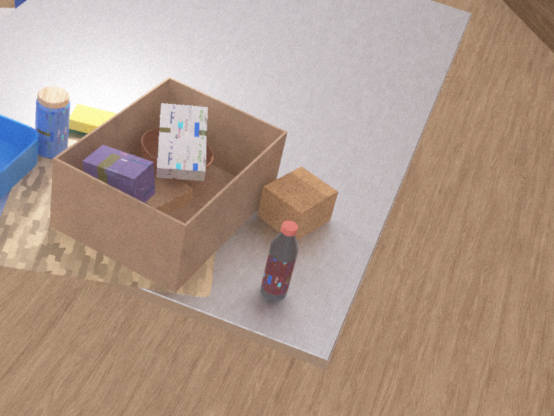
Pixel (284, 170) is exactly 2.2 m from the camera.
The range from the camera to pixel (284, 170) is 2.2 m.
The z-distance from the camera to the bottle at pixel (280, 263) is 1.81 m.
